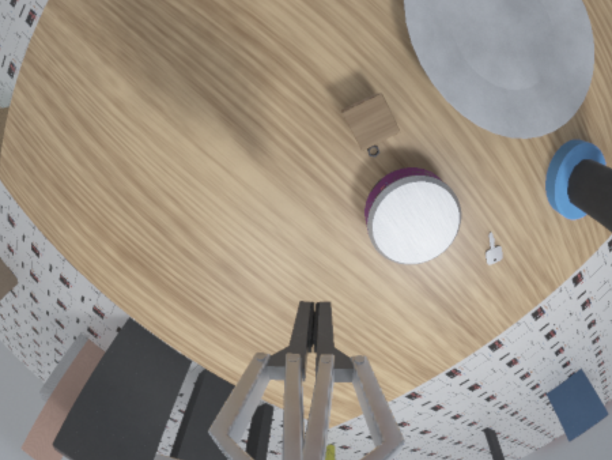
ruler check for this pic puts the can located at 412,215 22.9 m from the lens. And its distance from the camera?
It looks closer to 22.9 centimeters, so I'd double-check that 22.9 m.
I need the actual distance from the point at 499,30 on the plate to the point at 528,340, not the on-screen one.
166.8 centimeters
